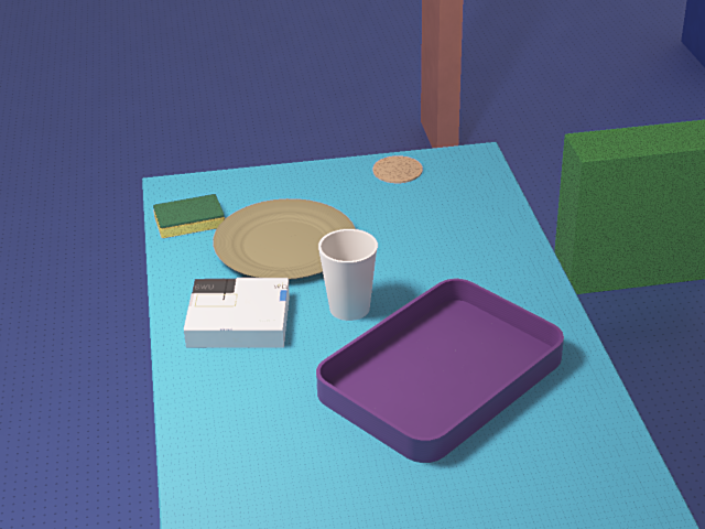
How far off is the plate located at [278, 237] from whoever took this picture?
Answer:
6.6 ft
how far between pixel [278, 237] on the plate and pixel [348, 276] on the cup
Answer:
0.9 ft
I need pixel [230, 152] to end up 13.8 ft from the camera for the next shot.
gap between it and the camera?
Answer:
12.6 ft
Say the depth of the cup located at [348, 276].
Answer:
5.8 ft
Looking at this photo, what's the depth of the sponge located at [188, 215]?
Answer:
6.6 ft
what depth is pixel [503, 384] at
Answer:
5.6 ft
